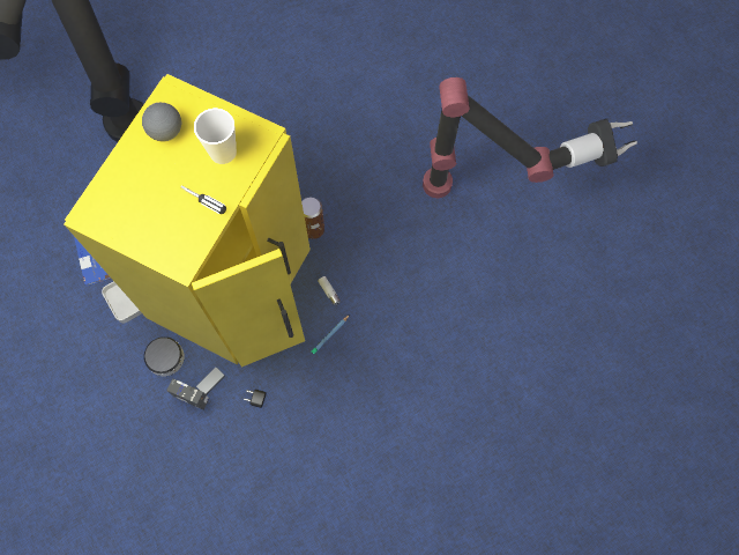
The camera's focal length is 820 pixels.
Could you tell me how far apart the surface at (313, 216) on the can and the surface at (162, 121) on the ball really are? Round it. My estimate is 53 cm.
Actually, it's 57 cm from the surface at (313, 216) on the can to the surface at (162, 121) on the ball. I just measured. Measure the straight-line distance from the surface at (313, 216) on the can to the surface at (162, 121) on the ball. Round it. You said it's 57 cm.
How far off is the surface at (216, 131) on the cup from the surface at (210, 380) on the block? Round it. I get 70 cm.
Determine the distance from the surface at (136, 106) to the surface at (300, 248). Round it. I get 62 cm.
